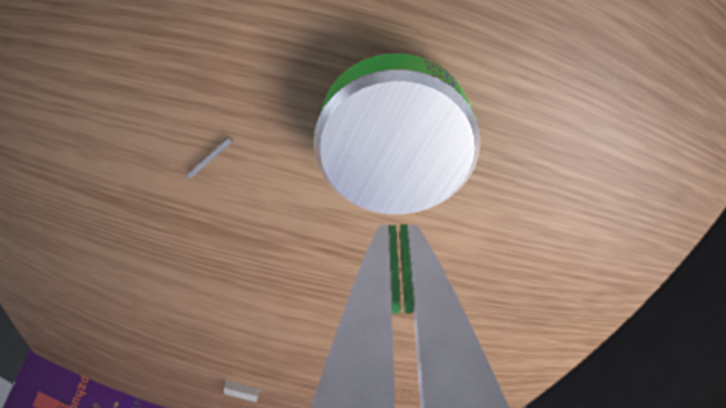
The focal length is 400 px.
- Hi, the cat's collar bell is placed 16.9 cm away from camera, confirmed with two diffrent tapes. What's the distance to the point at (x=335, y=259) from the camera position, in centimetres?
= 29.4
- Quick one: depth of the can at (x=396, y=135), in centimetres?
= 18.8
